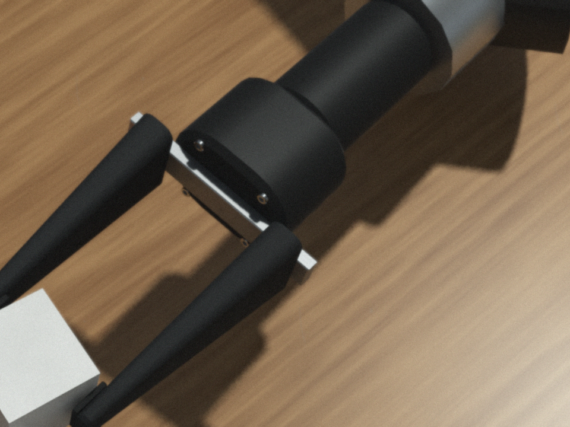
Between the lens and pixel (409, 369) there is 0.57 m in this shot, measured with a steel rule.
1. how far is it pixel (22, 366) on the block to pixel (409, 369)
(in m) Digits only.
0.18
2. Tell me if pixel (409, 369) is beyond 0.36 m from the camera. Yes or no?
yes
